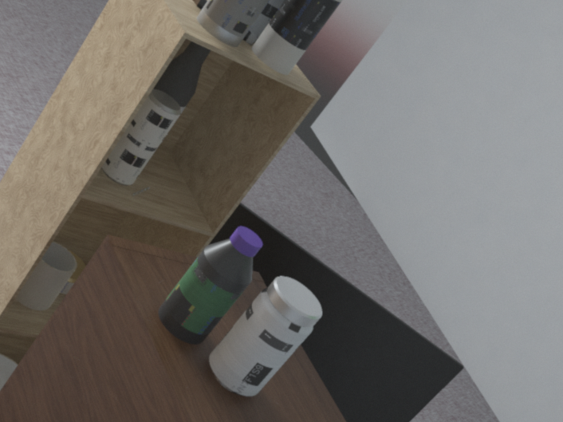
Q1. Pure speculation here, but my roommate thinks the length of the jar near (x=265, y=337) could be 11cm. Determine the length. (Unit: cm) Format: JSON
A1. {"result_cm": 12.6}

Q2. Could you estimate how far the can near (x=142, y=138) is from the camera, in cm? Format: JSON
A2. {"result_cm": 120.6}

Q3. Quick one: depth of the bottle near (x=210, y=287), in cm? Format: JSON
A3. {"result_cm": 87.2}

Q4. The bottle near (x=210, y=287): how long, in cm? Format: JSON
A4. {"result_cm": 13.3}

